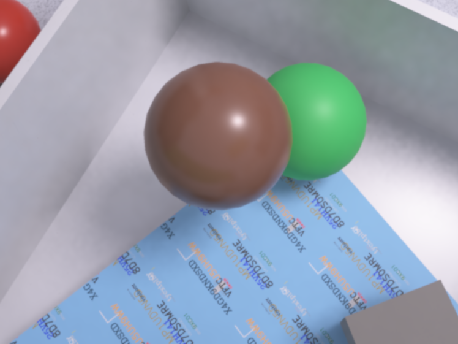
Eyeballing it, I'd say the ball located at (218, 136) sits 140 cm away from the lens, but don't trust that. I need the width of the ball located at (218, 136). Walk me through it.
Depth: about 22.6 cm
Edge pixels: (144, 136), (292, 136)
Size in the image = 292 - 144 = 148 px
Focal length: about 510 px
Actual size = depth * size in the image / focal length = 22.6 * 148 / 510 = 6.6 cm
